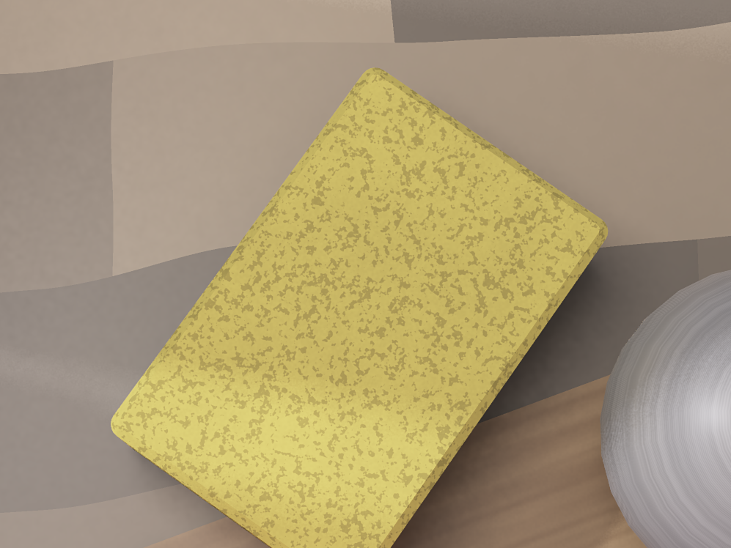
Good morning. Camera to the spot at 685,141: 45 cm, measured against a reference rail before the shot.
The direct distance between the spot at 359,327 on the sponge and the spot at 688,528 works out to 7.8 cm.
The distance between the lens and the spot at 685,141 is 45 cm.
